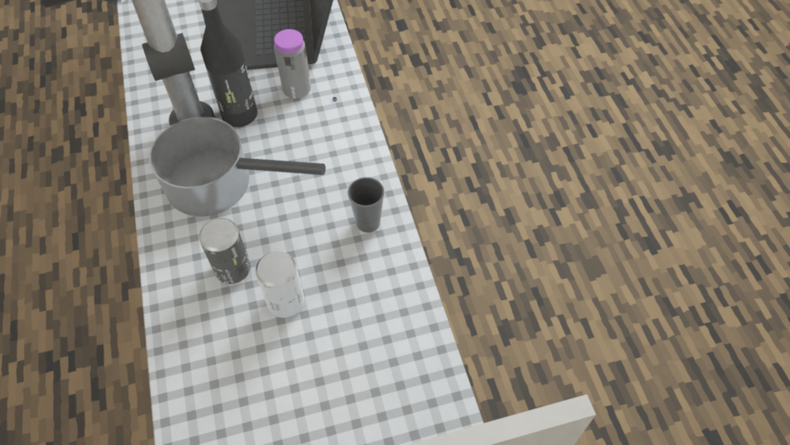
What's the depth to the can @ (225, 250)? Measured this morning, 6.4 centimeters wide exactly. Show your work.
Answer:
True size = 6.4 cm (your figure)
Endpoints: (207, 258), (243, 244)
Apparent size = √((243 − 207)² + (258 − 244)²) = 39 px
Focal length ≈ 700 px
Depth = focal length × true size / apparent size = 700 × 6.4 / 39 = 114.9 cm
